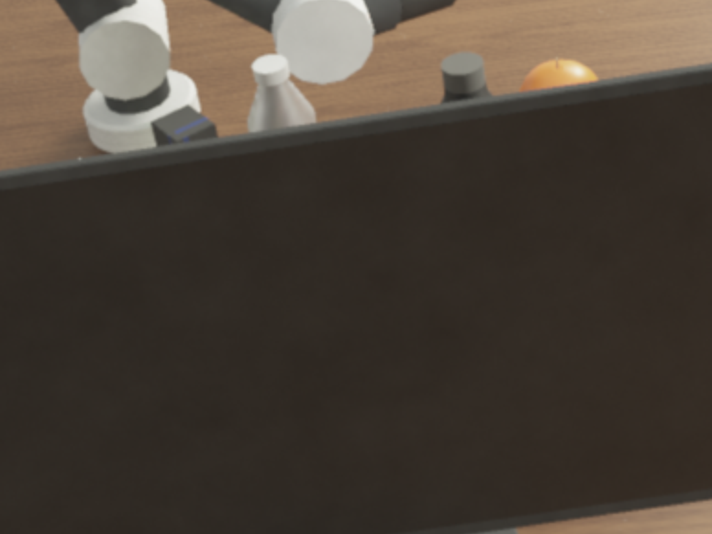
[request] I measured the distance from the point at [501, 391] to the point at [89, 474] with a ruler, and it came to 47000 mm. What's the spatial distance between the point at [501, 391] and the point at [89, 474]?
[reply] About 274 mm, going by the photo. Is 47000 mm a typo?
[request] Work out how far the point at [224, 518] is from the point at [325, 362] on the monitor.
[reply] The distance is about 149 mm.
